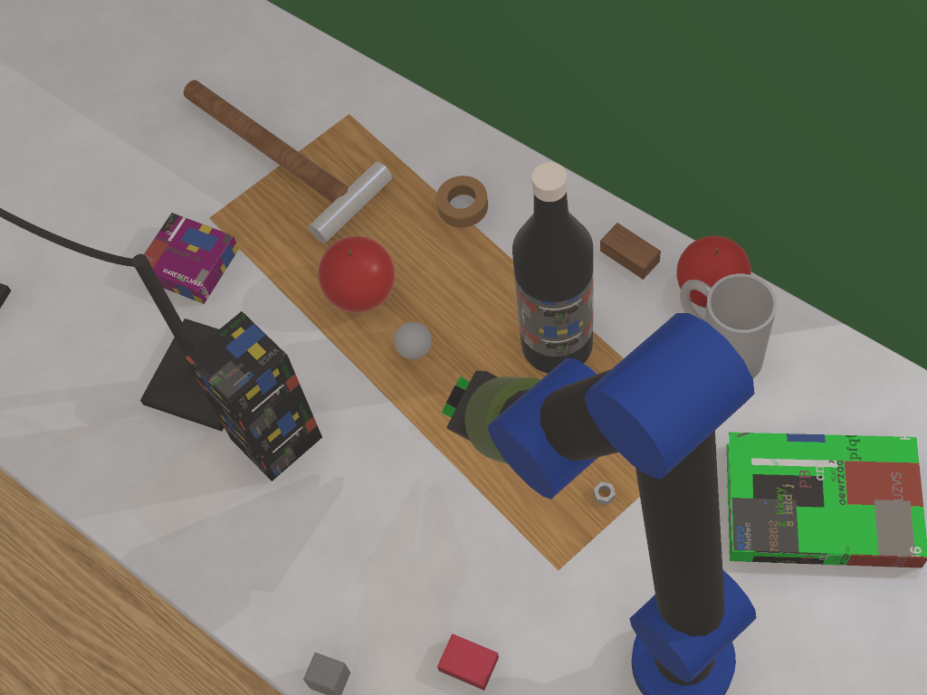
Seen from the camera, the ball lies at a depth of 1.39 m.
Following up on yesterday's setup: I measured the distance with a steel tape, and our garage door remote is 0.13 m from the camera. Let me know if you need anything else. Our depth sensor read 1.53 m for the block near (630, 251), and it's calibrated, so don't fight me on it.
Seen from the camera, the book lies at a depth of 1.36 m.
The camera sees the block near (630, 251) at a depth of 1.53 m.
